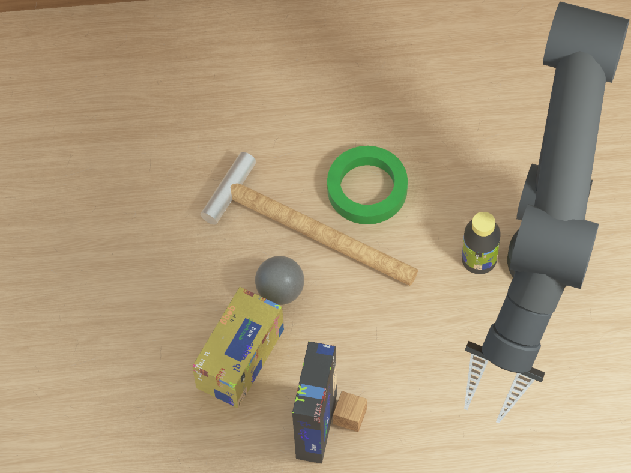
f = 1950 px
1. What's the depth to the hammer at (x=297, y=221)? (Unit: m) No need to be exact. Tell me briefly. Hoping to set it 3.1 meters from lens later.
Close to 2.7 meters.
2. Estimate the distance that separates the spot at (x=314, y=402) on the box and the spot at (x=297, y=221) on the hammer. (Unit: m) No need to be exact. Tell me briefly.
Straight line: 0.4 meters.
